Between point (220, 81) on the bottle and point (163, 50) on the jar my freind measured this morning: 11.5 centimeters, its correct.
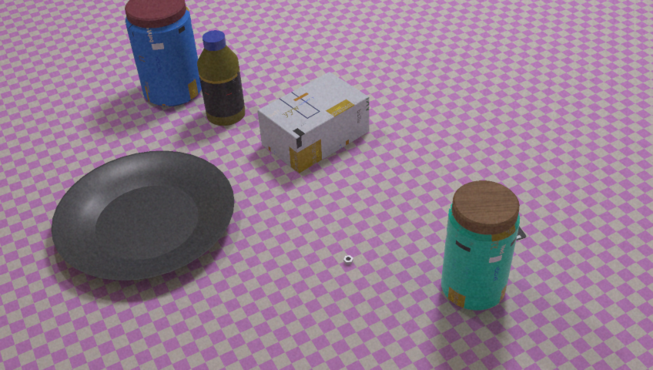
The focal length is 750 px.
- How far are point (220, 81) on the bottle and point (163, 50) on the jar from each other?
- 11.5 centimeters
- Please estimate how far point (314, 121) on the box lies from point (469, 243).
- 37.6 centimeters
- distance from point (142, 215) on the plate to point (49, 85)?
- 42.9 centimeters
